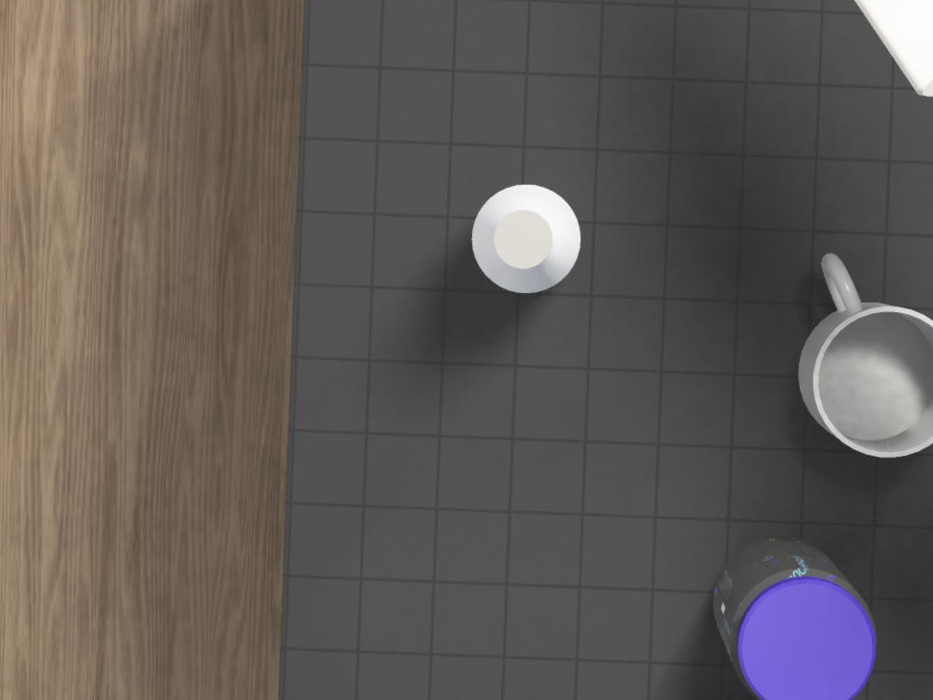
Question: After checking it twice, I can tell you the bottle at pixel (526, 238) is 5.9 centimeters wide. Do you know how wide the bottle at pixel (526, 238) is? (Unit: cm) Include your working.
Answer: Physical size ≈ 5.9 cm (as stated)
Answer: 5.9 cm
